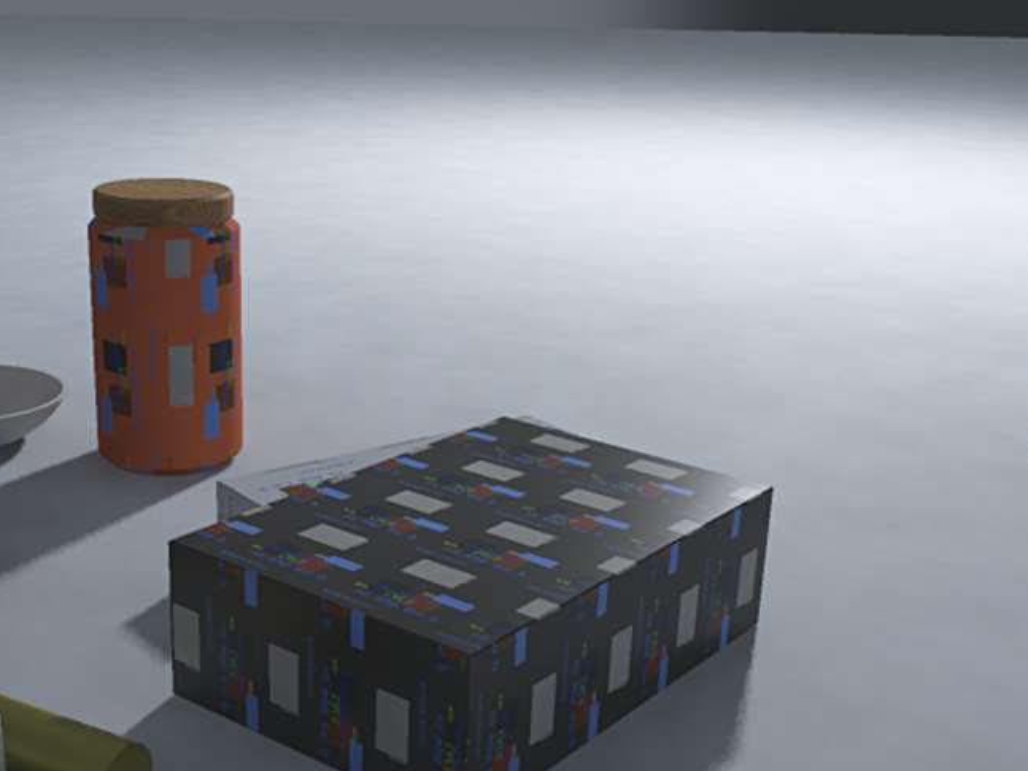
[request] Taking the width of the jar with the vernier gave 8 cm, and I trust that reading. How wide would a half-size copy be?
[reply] 4 cm
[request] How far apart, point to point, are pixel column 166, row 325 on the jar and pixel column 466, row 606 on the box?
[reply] 33.9 cm
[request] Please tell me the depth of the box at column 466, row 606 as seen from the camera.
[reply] 52.8 cm
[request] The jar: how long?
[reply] 16.3 cm
